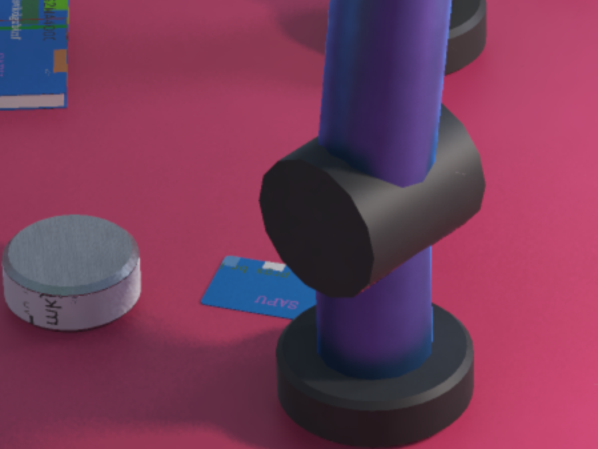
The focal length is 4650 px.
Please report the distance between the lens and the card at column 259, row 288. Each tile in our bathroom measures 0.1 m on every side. It's about 2.9 m away.
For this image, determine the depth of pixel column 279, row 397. 2.8 m, roughly.
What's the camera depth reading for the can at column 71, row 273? 2.9 m.
